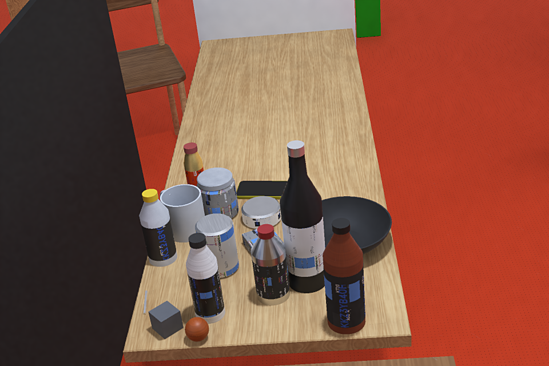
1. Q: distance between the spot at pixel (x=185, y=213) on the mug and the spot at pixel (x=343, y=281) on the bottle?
0.44 metres
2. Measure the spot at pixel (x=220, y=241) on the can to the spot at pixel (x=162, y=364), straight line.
1.08 metres
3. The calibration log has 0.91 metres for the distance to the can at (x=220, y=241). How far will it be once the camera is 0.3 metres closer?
0.61 metres
